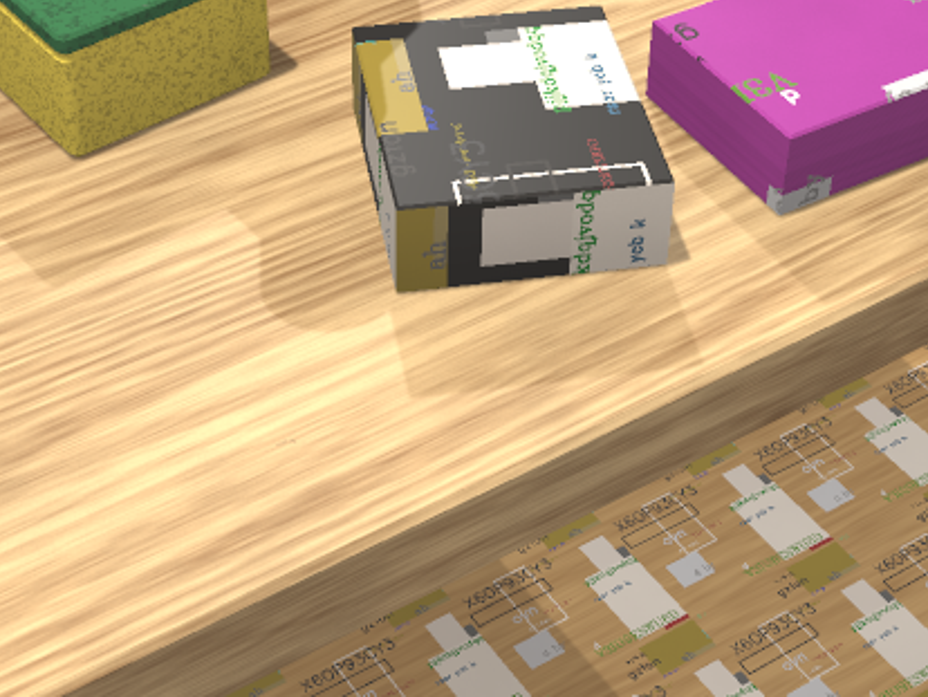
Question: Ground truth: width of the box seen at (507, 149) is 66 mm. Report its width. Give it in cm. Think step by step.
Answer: Physical span ≈ 6.6 cm (as stated)
So the width is 6.6 cm.
